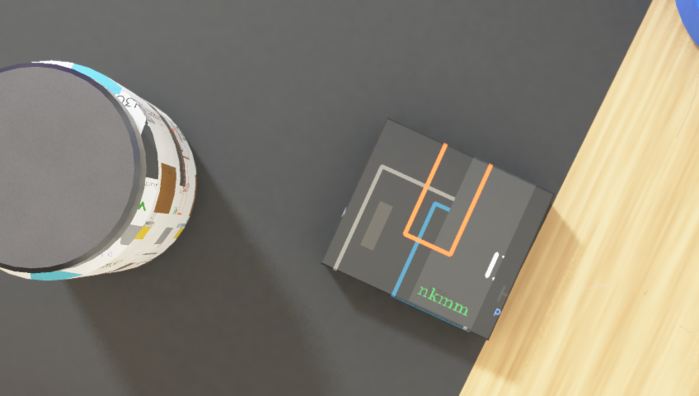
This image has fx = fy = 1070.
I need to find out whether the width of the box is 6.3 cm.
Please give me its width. 8.6 cm
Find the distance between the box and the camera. 50.1 cm
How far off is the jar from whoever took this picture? 40.7 cm
